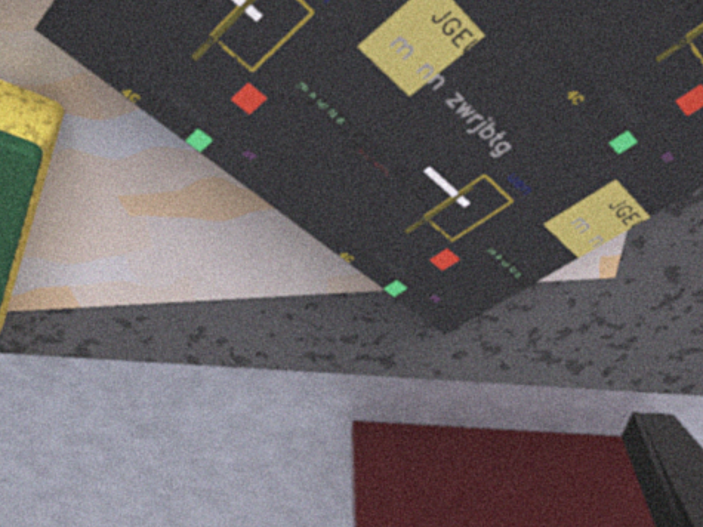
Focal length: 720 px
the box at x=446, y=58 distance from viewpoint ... 174 mm
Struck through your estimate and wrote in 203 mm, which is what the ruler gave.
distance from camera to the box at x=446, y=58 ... 203 mm
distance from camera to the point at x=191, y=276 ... 296 mm
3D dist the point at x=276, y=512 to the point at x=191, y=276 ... 2547 mm
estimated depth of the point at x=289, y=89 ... 208 mm
